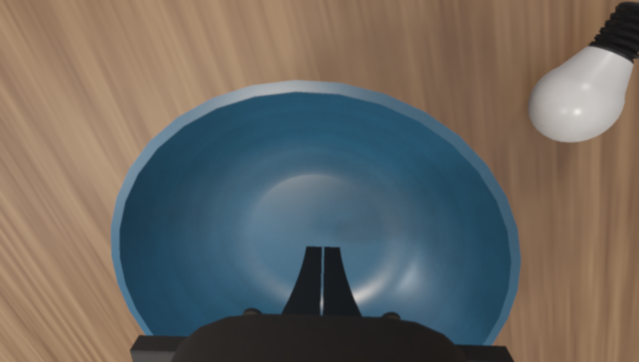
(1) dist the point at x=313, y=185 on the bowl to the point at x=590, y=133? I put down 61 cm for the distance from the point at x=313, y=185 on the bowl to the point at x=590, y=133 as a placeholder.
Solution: 9.5 cm.
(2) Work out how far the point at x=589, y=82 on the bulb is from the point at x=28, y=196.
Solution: 22.4 cm.
